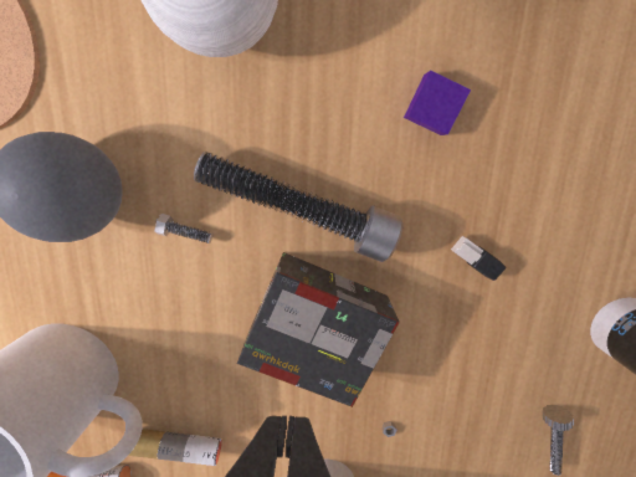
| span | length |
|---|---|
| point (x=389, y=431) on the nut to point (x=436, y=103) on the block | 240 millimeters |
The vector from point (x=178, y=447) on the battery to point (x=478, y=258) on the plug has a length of 255 millimeters.
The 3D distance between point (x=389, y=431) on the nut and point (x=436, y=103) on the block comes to 240 millimeters.
